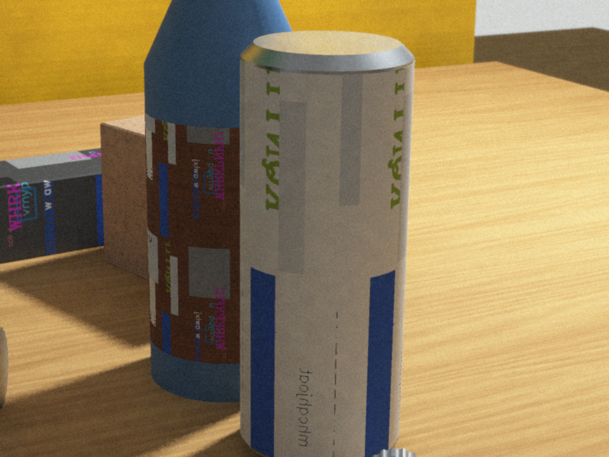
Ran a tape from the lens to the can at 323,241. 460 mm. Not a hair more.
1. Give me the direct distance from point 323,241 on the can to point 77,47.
approx. 801 mm
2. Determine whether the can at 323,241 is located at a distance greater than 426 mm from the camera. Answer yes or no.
yes
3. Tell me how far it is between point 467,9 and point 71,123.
approx. 537 mm
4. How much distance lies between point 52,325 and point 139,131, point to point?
approx. 118 mm
